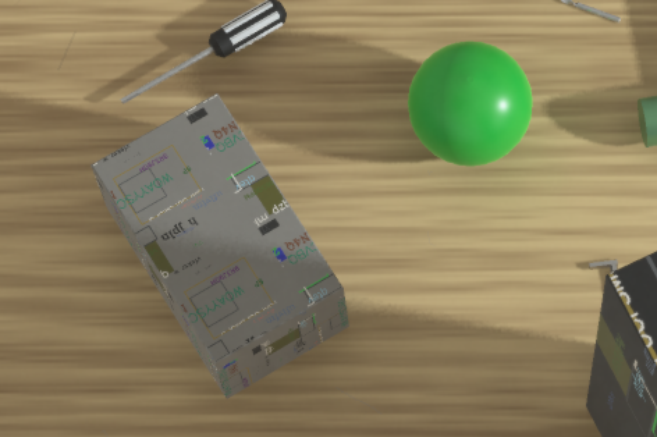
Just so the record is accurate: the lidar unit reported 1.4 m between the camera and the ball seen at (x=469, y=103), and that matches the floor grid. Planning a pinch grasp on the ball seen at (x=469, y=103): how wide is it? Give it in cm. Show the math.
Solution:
Depth: about 140.0 cm (given)
Edge pixels: (426, 146), (513, 60)
Size in the image = sqrt((513 - 426)^2 + (146 - 60)^2) = 122 px
Focal length: about 2630 px
Real size = depth * size in the image / focal length = 140.0 * 122 / 2630 = 6.5 cm
